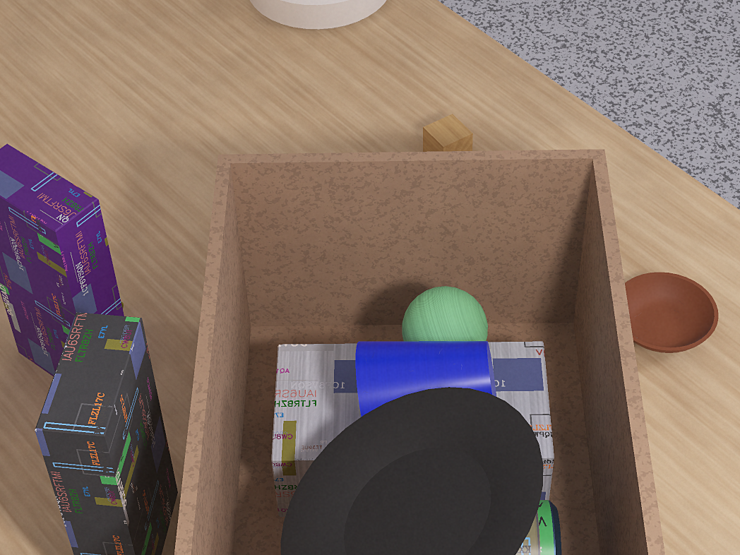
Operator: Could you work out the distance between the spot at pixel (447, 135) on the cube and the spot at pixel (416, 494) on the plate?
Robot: about 43.3 cm
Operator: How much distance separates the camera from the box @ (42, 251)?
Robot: about 97.2 cm
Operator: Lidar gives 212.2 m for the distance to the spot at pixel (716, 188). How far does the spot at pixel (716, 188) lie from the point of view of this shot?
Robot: Roughly 212.2 cm. The 212.2 m figure must have the wrong number or unit.
